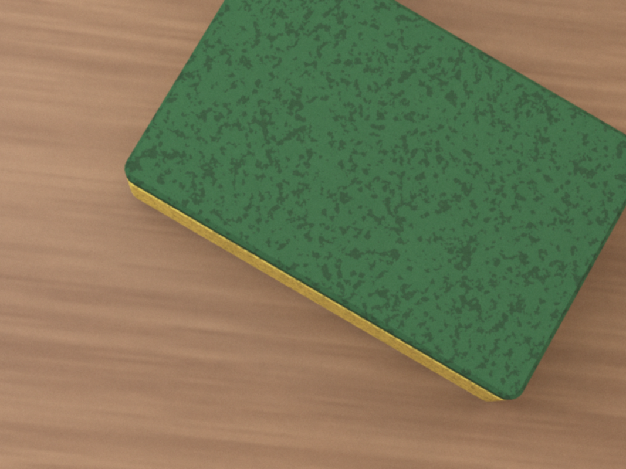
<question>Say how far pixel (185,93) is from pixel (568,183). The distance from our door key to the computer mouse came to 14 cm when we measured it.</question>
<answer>Approximately 8.7 cm</answer>
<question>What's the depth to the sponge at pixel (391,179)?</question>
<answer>Approximately 33 cm</answer>
